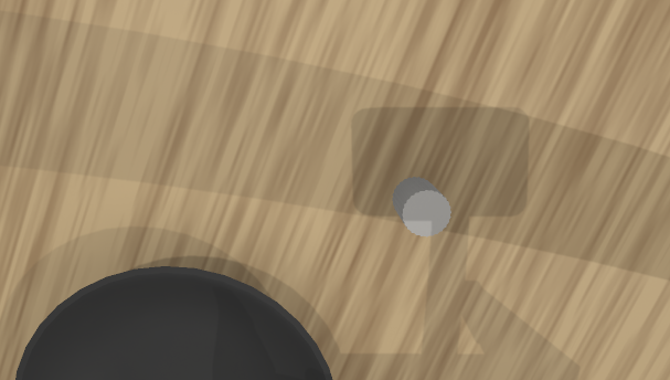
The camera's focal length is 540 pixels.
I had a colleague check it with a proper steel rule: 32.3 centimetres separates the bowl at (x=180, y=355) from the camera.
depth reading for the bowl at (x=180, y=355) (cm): 32.3
